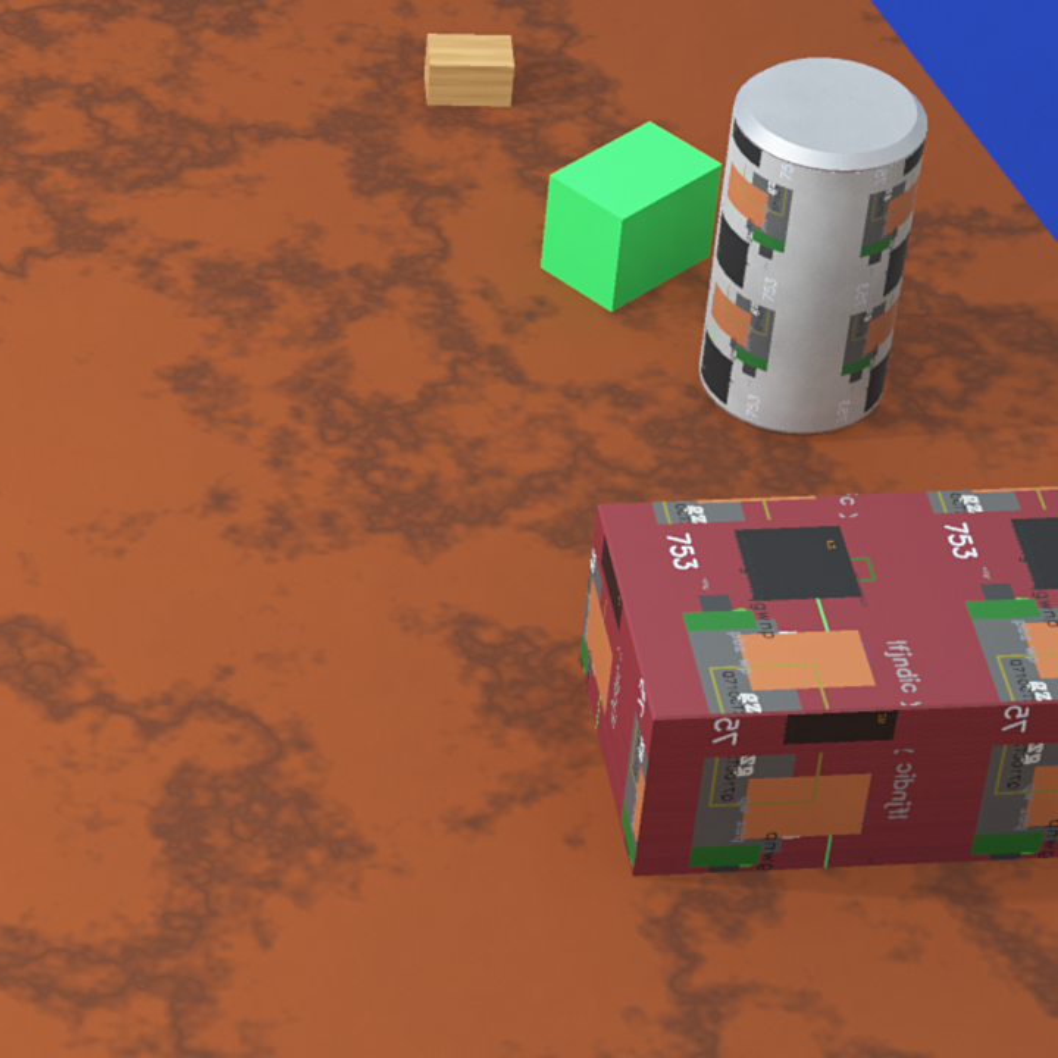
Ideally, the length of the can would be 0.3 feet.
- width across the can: 0.2 feet
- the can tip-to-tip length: 0.4 feet
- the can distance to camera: 4.8 feet
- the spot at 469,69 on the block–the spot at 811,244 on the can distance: 0.8 feet
